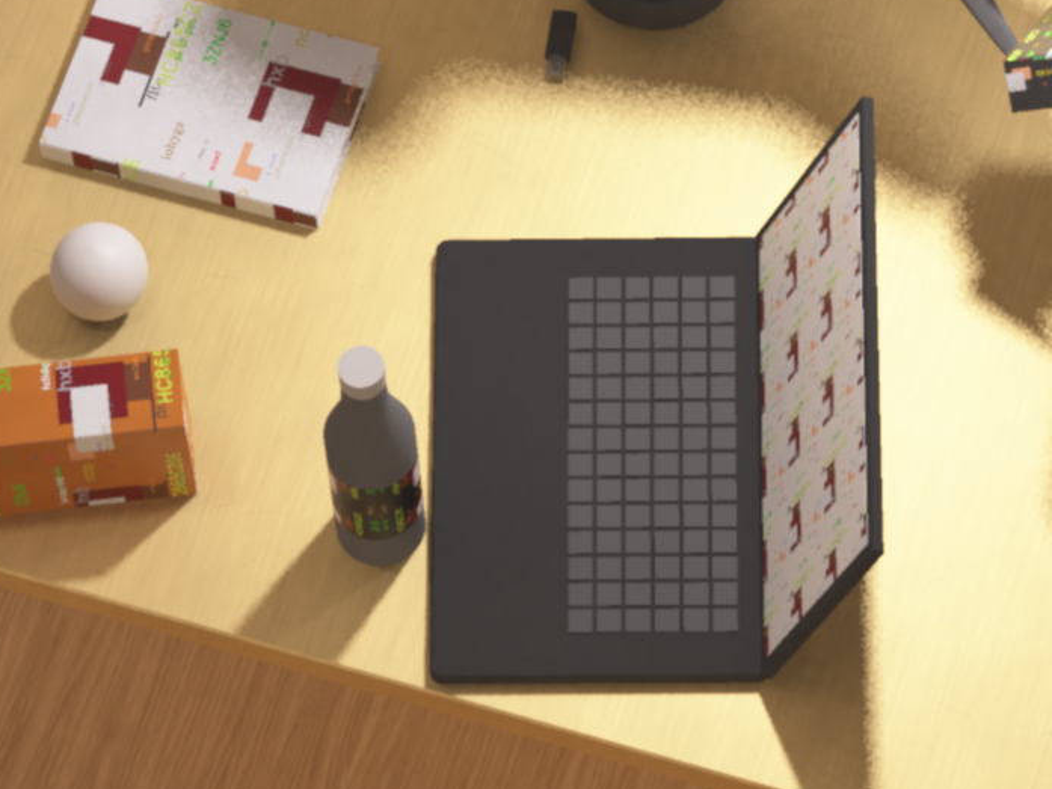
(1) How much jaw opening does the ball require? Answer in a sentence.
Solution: Width-wise, the ball comes in at 0.06 m.
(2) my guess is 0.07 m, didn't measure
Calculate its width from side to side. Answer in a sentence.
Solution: The true width of the ball is 0.06 m.
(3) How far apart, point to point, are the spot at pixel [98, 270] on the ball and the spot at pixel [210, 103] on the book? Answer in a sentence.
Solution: As the crow flies, the spot at pixel [98, 270] on the ball to the spot at pixel [210, 103] on the book is 0.17 m.
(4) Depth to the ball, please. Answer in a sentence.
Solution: The range from the camera to the ball is 4.08 m.
